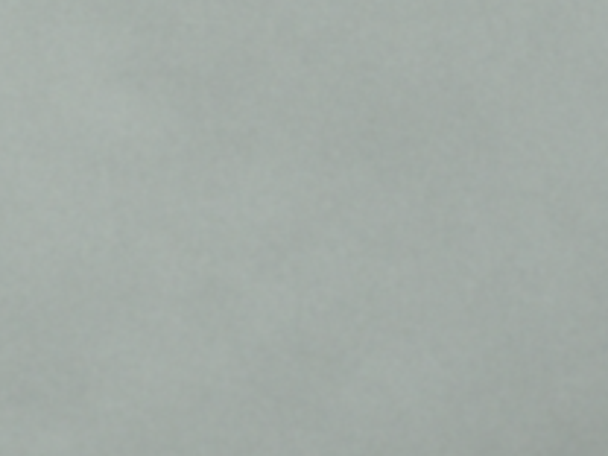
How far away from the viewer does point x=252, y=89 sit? 36.7 centimetres
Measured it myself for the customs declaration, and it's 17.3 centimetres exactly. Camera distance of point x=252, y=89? 17.3 centimetres
